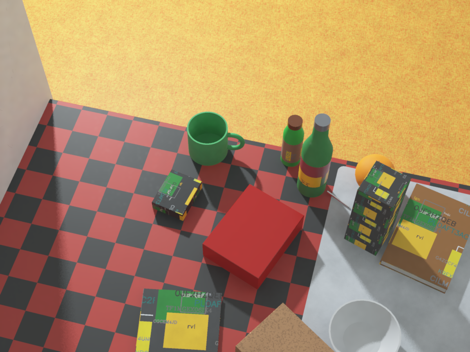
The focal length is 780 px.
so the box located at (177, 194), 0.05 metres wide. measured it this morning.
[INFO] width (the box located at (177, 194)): 0.05 metres
